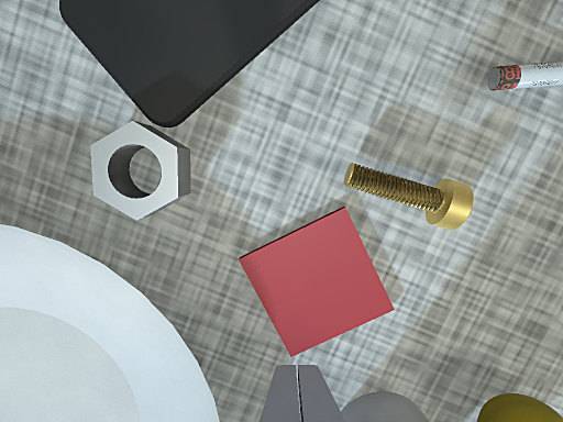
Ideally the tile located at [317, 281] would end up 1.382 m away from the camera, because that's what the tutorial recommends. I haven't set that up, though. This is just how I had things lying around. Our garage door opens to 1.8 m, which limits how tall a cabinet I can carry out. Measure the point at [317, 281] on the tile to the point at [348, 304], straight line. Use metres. about 0.021 m
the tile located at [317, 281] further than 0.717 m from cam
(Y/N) N
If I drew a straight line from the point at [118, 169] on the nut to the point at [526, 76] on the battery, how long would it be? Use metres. about 0.193 m
